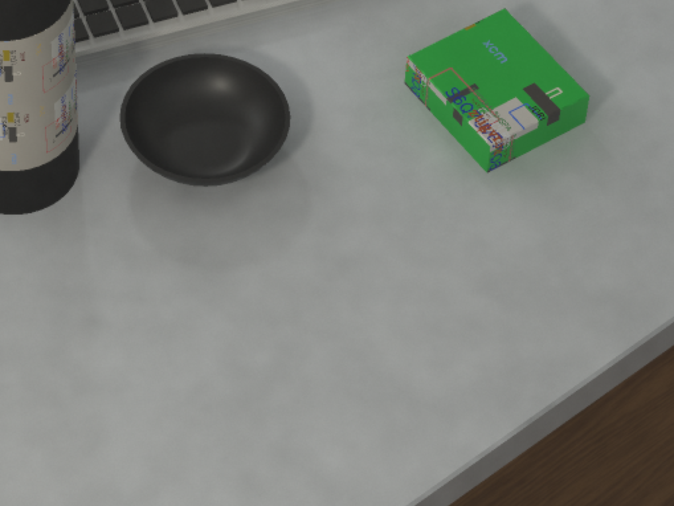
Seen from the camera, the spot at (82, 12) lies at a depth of 1.79 m.
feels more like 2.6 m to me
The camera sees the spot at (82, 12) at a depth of 1.79 m.
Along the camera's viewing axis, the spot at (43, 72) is 1.62 m out.
